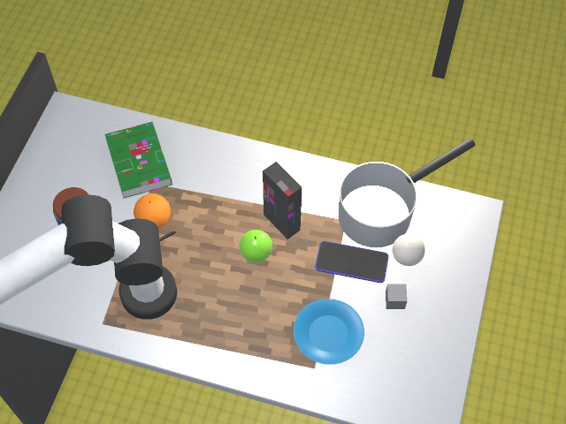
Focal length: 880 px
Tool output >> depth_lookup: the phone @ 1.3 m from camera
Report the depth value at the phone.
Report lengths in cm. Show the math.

Distance ~ 130.0 cm (your figure)
Answer: 130.0 cm
